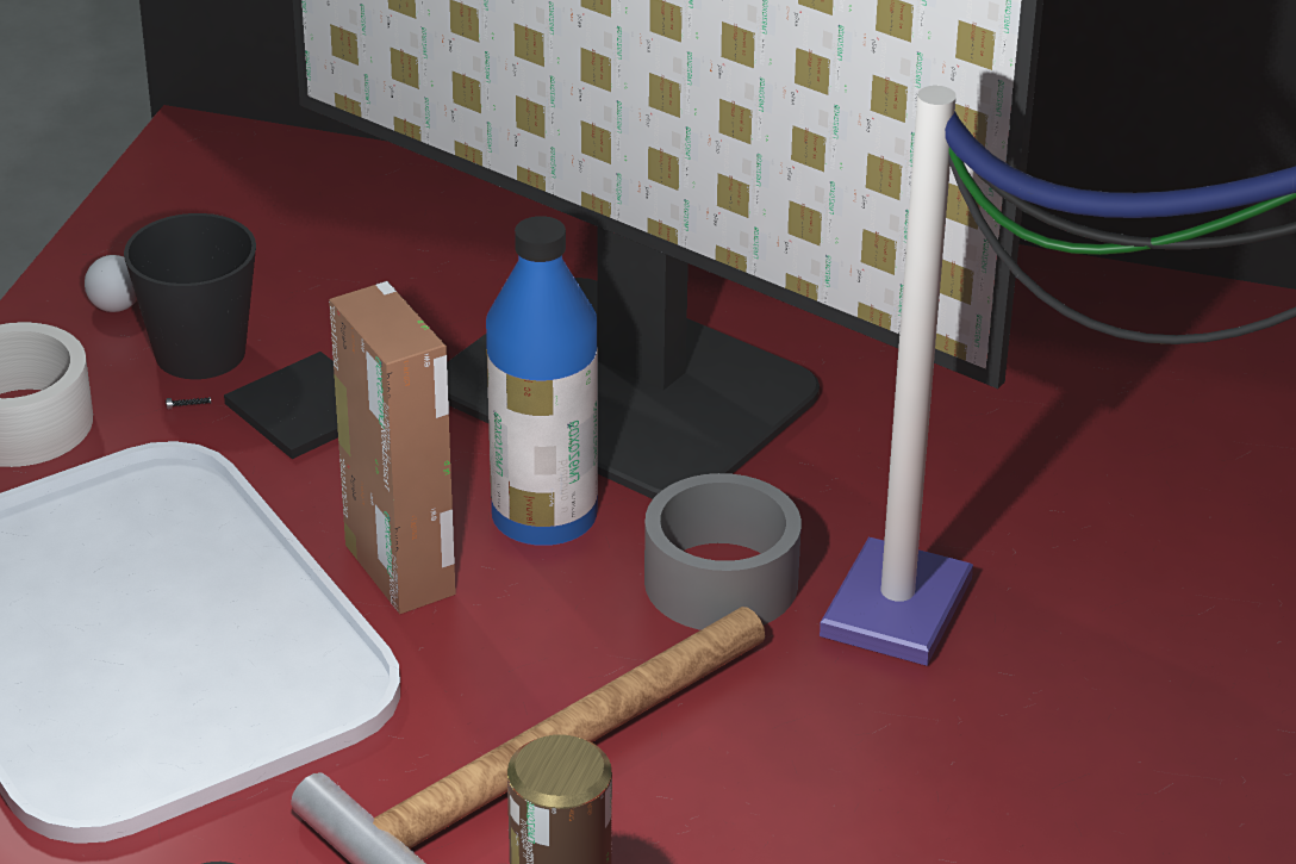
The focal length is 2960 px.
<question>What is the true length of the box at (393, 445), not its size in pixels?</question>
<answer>Around 0.2 m</answer>
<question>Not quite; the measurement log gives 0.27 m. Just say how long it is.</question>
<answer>0.27 m</answer>
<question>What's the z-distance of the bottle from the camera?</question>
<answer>Around 2.35 m</answer>
